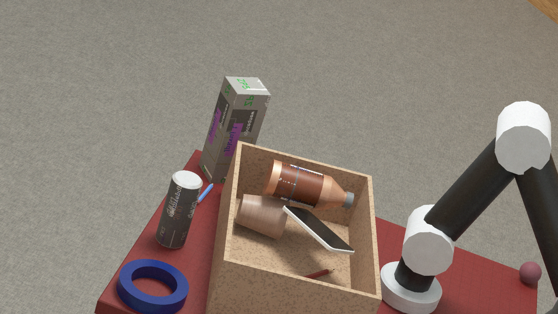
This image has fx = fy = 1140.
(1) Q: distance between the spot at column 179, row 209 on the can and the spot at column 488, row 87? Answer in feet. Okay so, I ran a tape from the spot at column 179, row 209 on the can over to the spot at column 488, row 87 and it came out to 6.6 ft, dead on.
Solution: 6.6
